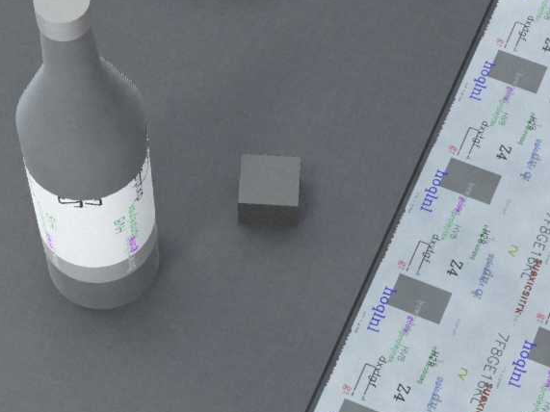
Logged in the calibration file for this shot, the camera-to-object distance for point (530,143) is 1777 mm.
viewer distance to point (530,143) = 1777 mm.
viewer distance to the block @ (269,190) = 997 mm.
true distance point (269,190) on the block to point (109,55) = 152 mm.
